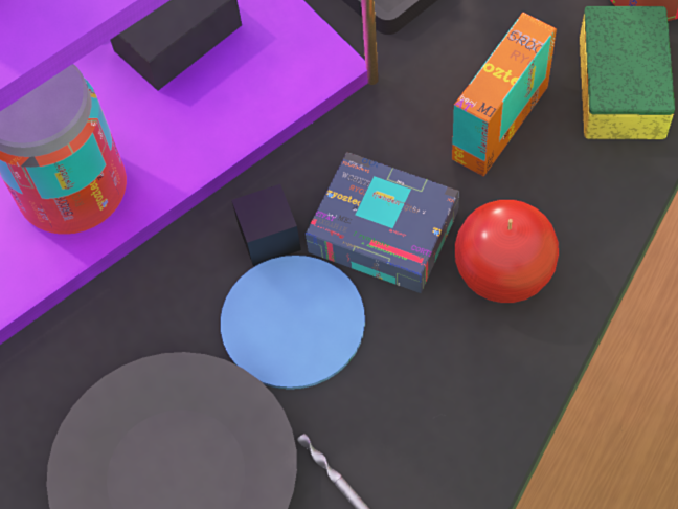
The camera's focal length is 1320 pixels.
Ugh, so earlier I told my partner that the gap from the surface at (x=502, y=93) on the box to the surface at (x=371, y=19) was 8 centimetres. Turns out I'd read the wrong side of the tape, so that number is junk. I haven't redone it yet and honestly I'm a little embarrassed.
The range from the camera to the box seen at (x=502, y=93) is 88.4 centimetres.
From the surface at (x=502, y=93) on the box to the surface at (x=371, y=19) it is 10.5 centimetres.
